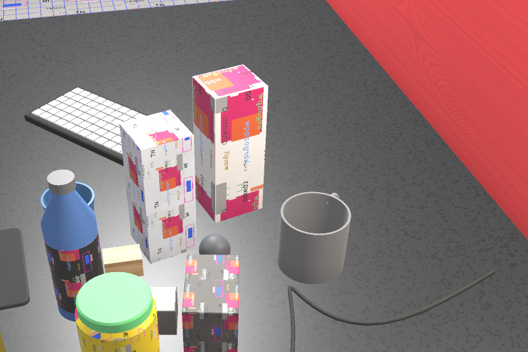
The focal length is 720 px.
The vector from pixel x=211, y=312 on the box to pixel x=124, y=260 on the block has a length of 8.2 in.
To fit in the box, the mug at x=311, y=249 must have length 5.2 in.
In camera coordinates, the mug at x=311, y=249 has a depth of 35.9 in.
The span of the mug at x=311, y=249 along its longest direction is 4.9 in.
